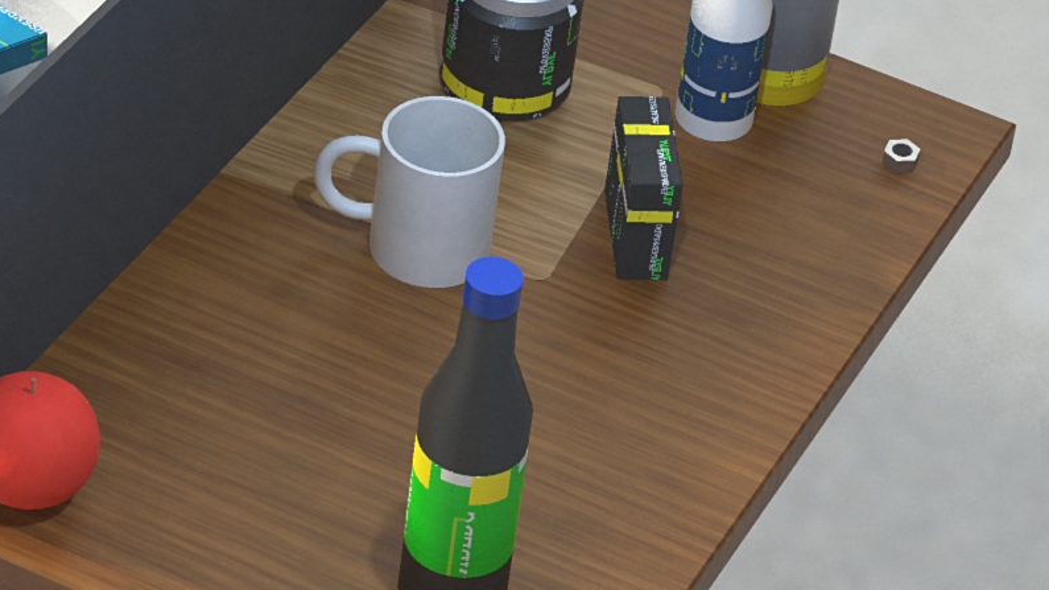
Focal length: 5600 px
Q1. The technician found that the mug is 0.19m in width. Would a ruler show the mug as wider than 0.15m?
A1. Yes

